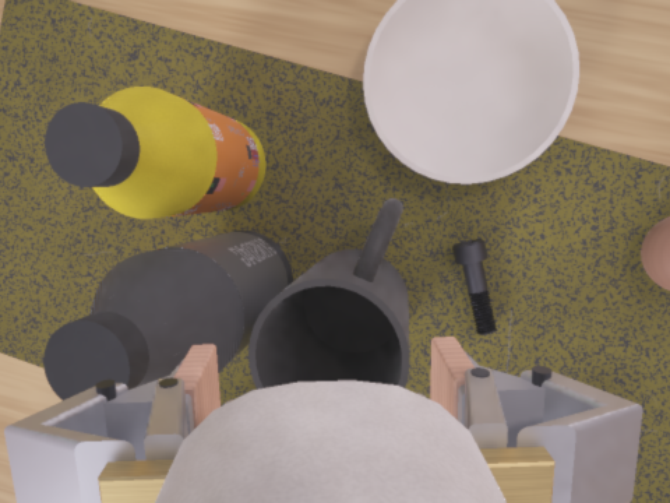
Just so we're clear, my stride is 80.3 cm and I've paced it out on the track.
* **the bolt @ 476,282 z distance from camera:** 30.5 cm
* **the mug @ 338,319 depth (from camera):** 32.9 cm
